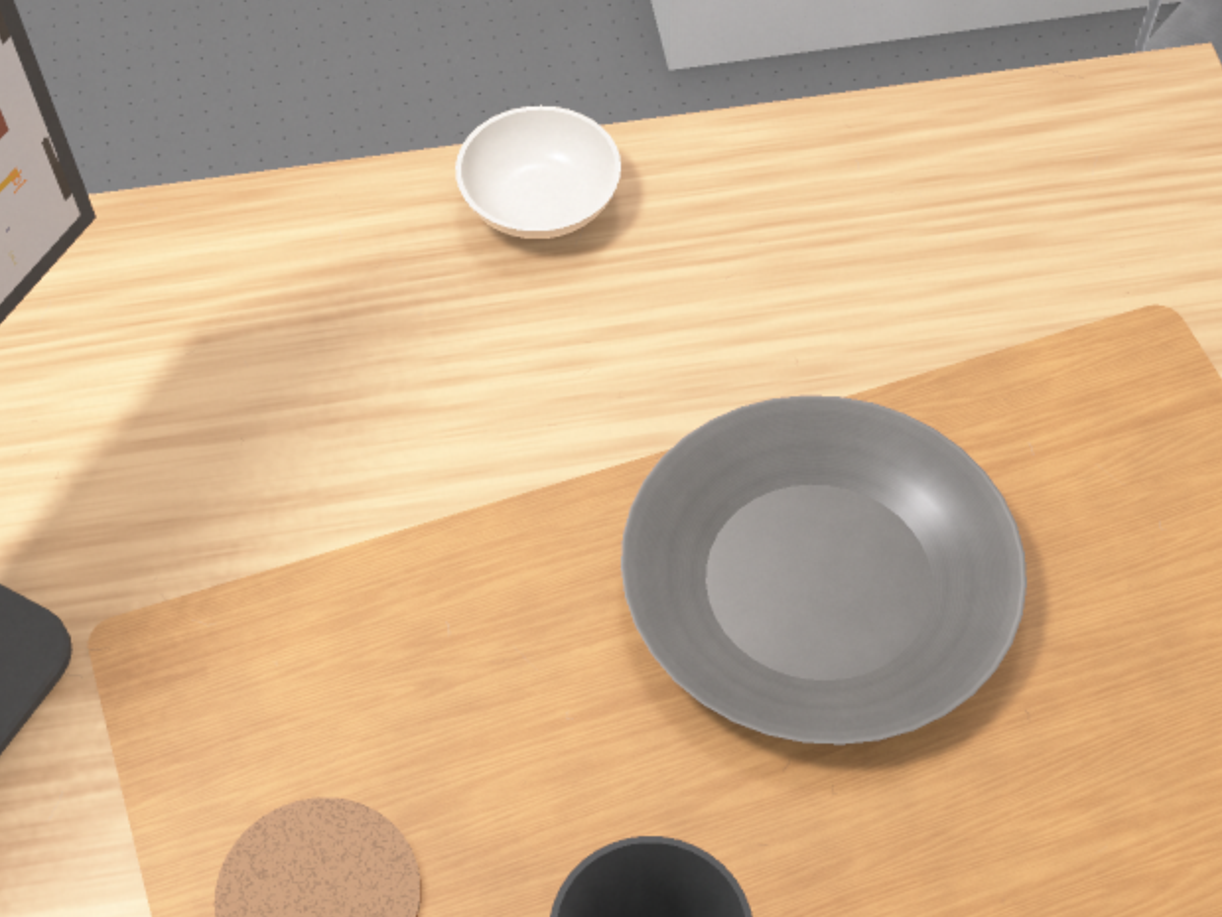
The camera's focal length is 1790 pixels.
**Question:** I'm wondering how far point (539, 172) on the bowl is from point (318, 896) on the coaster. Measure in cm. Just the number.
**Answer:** 45.1

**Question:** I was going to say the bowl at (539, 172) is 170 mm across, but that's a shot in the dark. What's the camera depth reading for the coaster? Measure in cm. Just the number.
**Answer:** 82.2

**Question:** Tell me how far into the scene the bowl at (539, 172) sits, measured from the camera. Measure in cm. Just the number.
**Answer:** 103.5

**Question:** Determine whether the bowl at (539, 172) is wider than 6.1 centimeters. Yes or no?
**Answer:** yes

